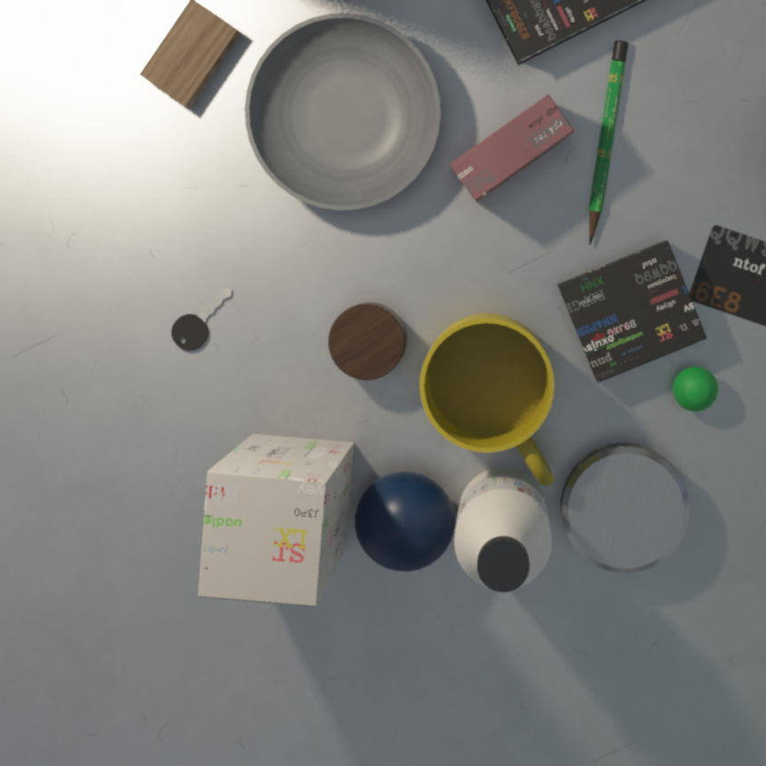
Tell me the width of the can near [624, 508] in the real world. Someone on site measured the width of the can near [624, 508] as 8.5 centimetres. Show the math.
Actual span ≈ 8.5 cm (as stated)
Answer: 8.5 cm
